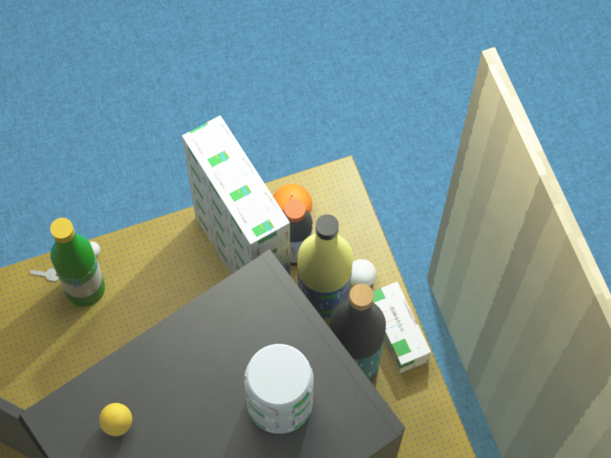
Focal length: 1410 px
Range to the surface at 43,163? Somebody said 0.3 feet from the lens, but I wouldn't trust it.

about 9.9 feet

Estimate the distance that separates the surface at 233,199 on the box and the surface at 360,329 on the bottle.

about 0.8 feet

